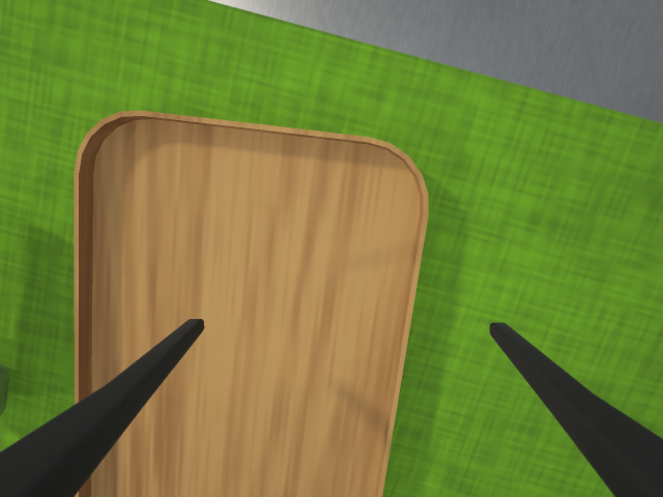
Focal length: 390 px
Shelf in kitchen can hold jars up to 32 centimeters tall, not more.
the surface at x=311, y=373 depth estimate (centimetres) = 19
